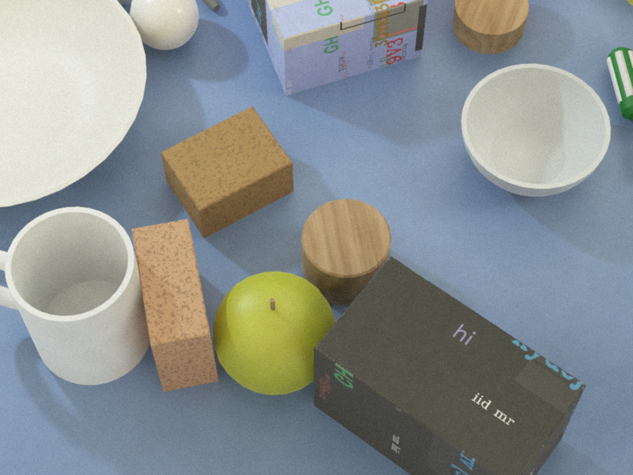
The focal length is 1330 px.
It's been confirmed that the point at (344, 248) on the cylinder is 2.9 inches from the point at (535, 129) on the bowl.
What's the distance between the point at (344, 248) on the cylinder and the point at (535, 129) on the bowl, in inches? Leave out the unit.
2.9
